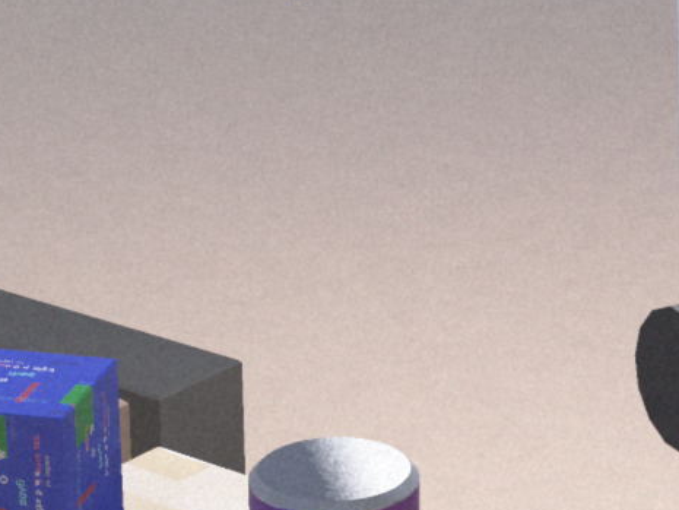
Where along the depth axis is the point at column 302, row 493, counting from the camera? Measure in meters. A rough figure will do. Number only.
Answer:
1.11
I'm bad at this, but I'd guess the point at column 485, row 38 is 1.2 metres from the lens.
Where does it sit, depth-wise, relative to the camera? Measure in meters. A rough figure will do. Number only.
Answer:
5.36
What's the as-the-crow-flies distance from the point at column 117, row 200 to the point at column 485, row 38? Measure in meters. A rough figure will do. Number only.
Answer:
1.21
